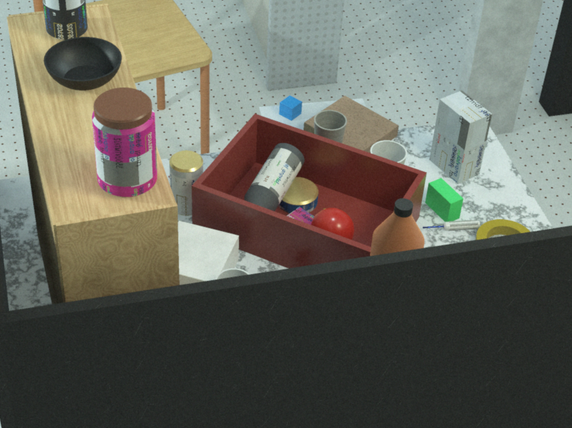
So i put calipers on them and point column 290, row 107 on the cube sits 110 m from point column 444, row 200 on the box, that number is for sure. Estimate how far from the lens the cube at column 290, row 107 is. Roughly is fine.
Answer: About 2.5 m
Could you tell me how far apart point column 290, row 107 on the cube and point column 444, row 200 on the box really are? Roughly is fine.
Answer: 110 m can't be right. It looks like about 0.4 m.
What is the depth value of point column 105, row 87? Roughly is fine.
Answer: About 1.7 m
